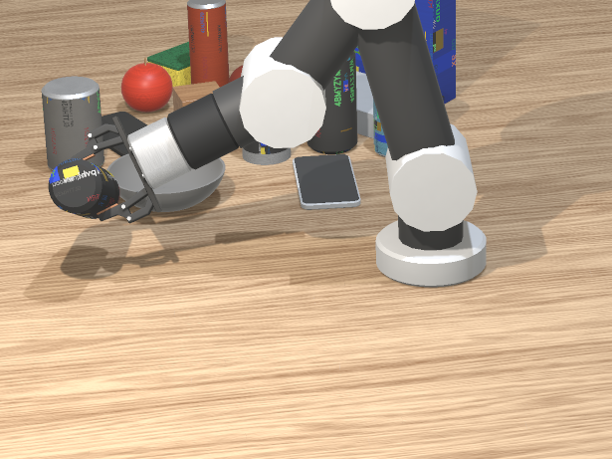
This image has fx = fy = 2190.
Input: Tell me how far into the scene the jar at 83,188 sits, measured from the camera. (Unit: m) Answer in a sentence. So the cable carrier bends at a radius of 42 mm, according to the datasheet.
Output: It's 2.42 meters away.
